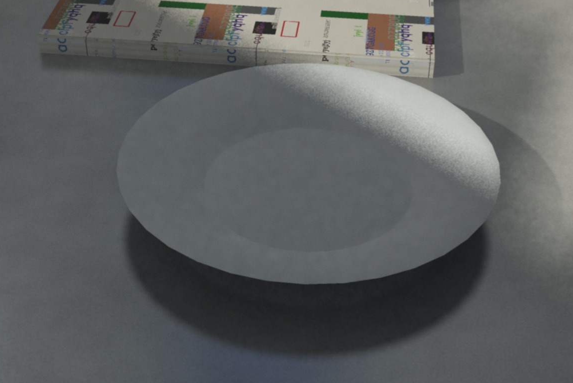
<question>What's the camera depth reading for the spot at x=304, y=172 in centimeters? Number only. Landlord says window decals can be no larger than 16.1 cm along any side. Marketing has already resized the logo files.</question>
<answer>42</answer>
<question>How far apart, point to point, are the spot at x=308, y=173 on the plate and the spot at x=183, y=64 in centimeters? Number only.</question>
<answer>11</answer>
